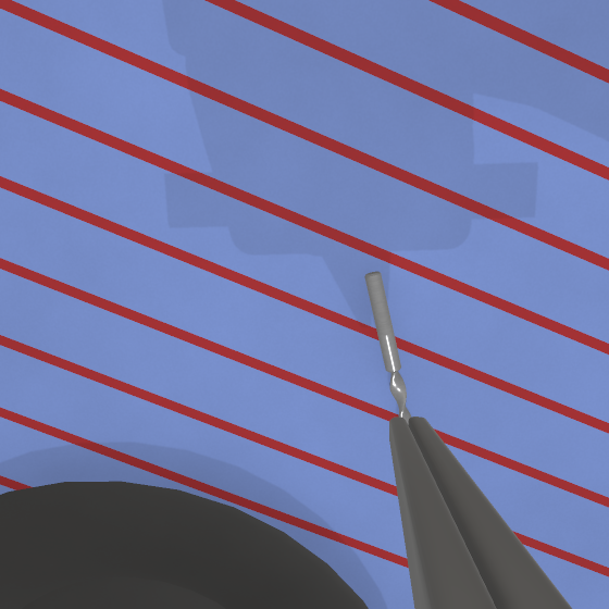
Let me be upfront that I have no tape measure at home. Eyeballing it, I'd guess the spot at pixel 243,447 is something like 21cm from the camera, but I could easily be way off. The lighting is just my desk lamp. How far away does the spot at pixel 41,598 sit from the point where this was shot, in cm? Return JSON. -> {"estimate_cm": 17}
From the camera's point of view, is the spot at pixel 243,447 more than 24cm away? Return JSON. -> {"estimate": false}
